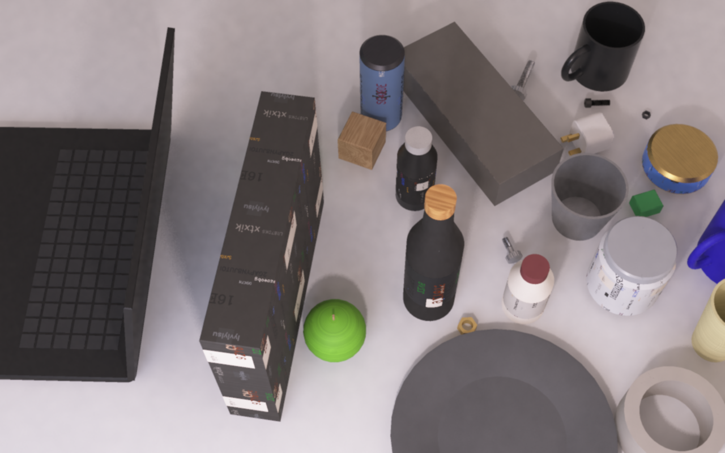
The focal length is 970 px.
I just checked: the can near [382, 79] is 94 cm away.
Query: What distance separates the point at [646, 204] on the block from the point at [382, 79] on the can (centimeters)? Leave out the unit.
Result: 28.8
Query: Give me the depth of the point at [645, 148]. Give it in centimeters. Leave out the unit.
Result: 99.7
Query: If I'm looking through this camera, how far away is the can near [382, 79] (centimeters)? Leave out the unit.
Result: 94
